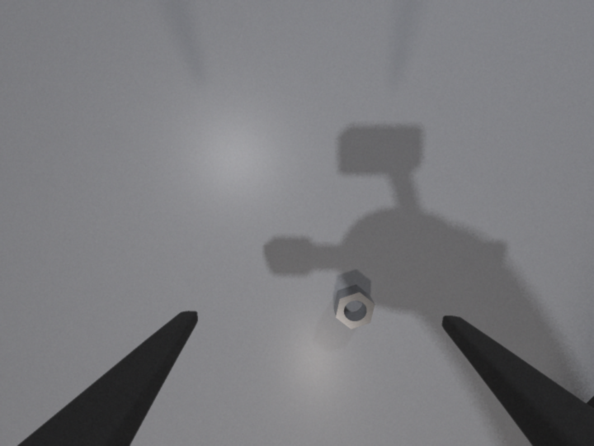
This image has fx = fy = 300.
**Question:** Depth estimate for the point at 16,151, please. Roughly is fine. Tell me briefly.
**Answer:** It's about 20 cm away.

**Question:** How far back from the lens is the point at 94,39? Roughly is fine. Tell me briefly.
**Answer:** It's roughly 19 cm from the lens.

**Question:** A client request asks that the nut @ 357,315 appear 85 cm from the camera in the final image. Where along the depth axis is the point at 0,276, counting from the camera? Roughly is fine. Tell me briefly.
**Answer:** Maybe 22 cm.

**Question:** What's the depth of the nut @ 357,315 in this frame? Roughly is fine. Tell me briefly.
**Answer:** About 22 cm from the camera.

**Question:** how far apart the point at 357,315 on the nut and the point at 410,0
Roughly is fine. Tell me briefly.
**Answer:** The distance is about 21 cm.

